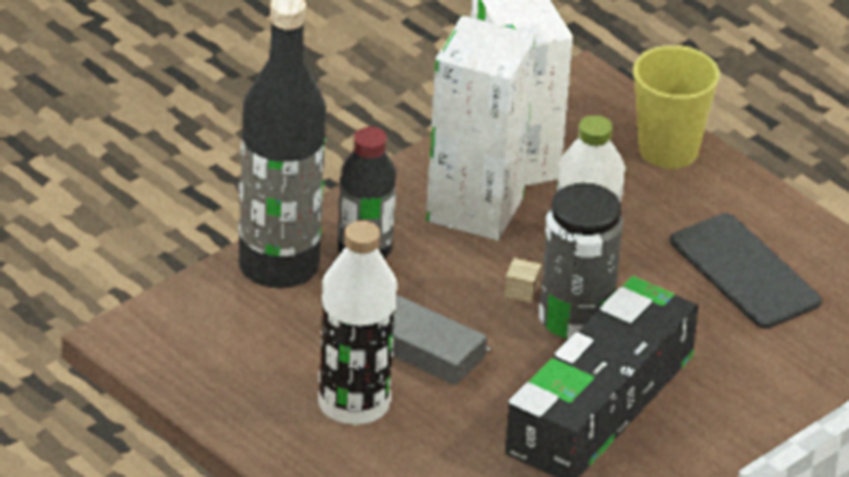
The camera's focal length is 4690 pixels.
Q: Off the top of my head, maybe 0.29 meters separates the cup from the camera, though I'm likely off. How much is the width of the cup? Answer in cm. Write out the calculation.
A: Depth ≈ 448.5 cm
Edges: (637, 106), (710, 106)
Span in the image = 710 - 637 = 73 px
Real span = depth * span in the image / focal length = 448.5 * 73 / 4690 = 7.0 cm
